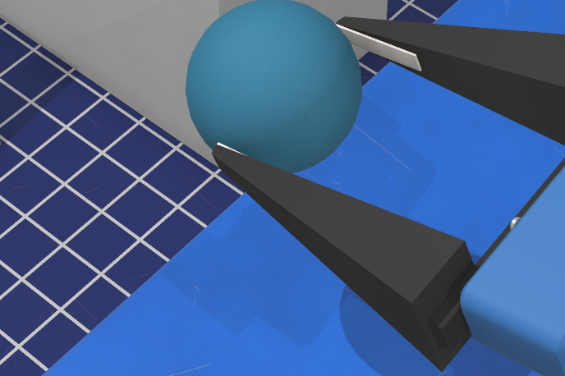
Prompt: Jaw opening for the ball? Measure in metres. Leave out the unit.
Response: 0.065

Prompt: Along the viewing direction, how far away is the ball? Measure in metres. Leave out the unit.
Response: 0.565

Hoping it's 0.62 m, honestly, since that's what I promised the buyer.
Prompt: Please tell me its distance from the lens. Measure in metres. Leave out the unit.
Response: 0.565

